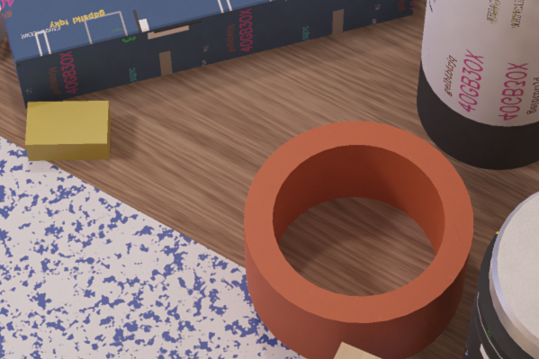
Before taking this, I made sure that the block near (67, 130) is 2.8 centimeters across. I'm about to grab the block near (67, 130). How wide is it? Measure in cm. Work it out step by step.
Physical size ≈ 2.8 cm (given)
Answer: 2.8 cm
